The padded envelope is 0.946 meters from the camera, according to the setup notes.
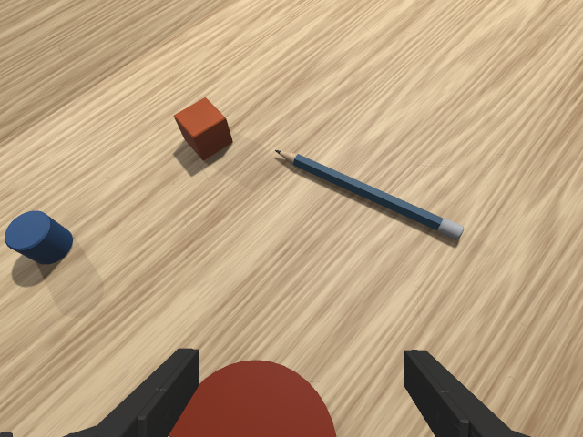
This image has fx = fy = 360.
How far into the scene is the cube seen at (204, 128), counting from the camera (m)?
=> approximately 0.264 meters
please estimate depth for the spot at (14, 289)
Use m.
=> approximately 0.244 meters
